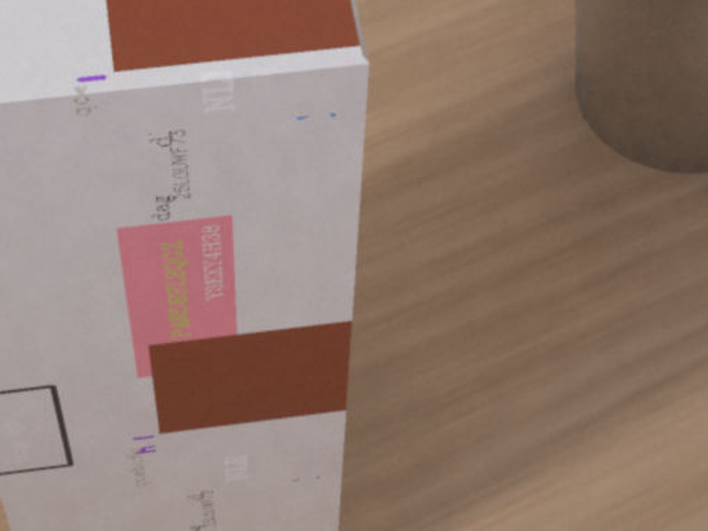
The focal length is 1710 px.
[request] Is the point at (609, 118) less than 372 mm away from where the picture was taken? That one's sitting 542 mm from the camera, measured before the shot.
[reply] no
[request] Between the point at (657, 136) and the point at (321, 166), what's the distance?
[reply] 252 mm
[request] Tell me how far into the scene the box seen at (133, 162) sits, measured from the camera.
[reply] 293 mm
